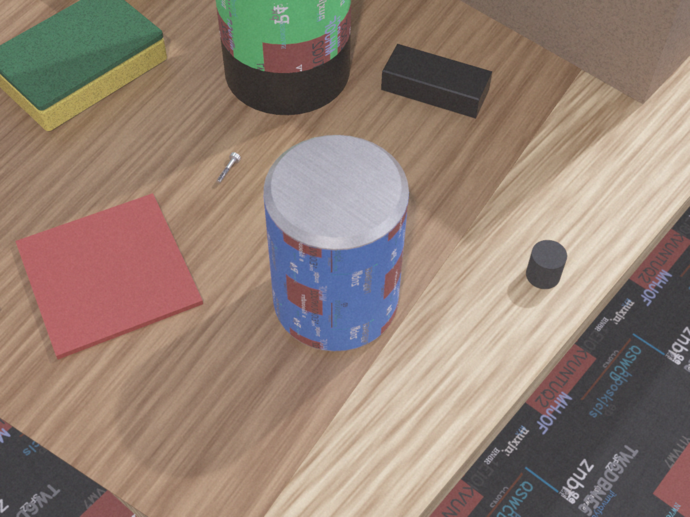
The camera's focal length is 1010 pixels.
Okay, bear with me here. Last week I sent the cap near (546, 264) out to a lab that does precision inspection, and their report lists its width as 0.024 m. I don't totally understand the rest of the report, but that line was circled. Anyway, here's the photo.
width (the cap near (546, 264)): 0.024 m
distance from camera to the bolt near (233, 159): 0.764 m
